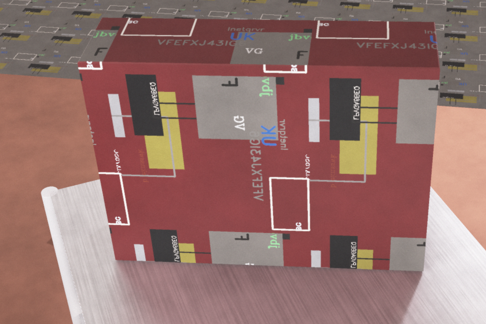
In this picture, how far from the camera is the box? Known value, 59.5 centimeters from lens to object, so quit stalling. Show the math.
Distance ≈ 59.5 cm (given)
So the depth is 59.5 cm.
